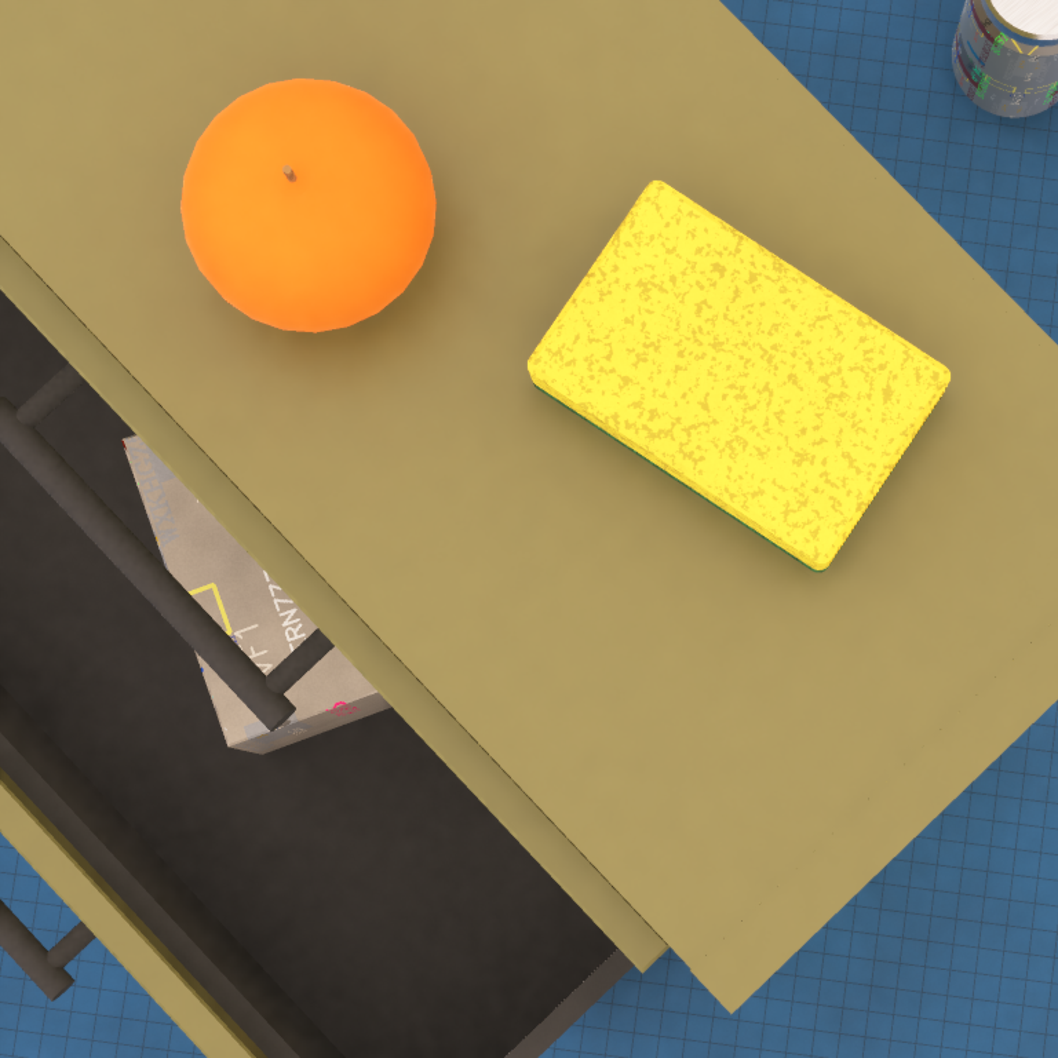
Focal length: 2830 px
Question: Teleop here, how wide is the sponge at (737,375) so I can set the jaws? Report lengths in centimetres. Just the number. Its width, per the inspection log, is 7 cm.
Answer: 7

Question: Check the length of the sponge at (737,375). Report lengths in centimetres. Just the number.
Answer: 10.4

